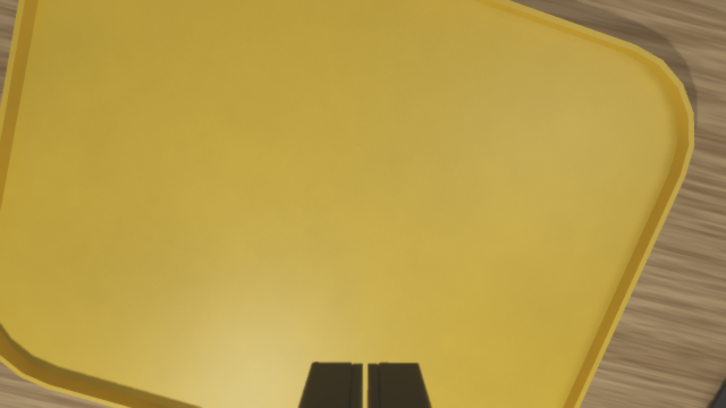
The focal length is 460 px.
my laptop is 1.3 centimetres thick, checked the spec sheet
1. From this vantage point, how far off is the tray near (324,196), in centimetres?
22.4 centimeters
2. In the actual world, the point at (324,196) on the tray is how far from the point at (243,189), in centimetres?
4 centimeters
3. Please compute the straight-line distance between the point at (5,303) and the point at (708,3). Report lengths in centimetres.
36.8 centimeters
